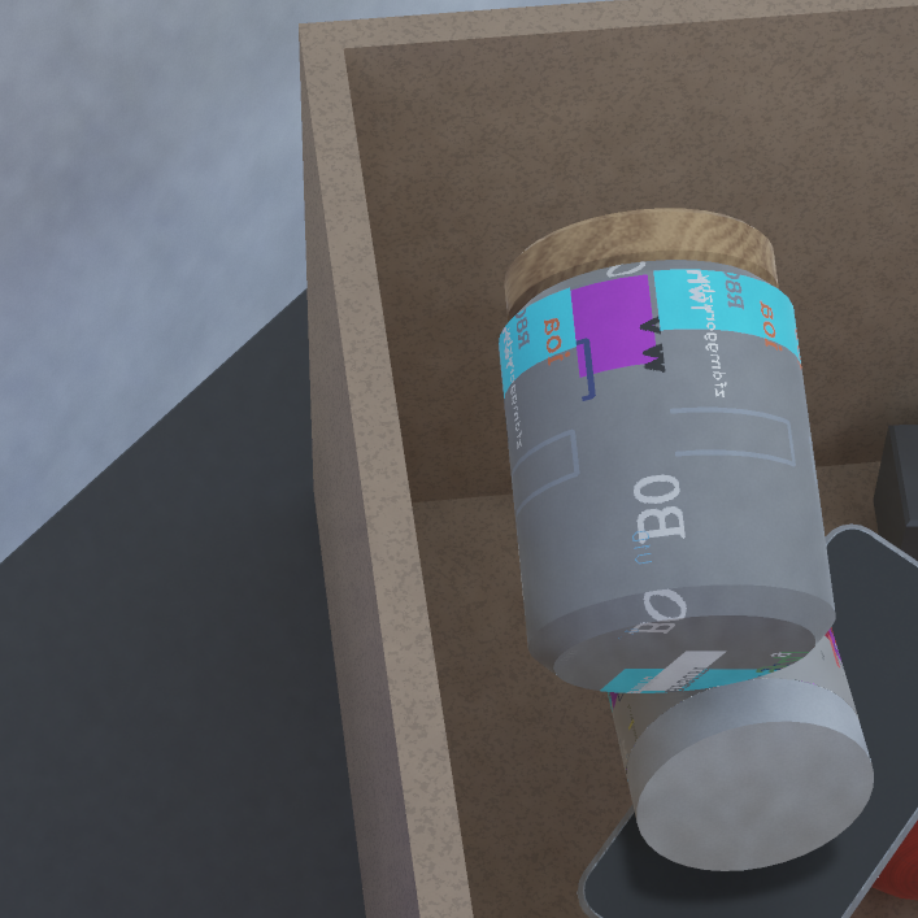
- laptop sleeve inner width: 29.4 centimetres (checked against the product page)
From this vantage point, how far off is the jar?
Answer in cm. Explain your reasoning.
Actual size ≈ 7.8 cm
Endpoints: (511, 469), (810, 431)
Size in the image = √((810 − 511)² + (469 − 431)²) = 301 px
Focal length ≈ 2900 px
Distance = focal length × actual size / size in the image = 2900 × 7.8 / 301 = 75.1 cm
